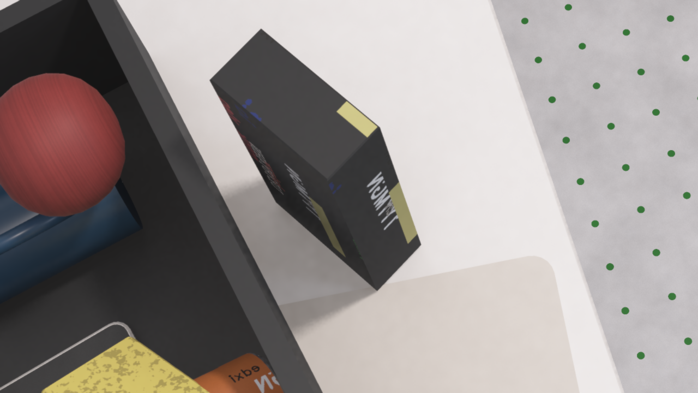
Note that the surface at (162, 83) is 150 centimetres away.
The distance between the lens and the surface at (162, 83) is 150 centimetres.
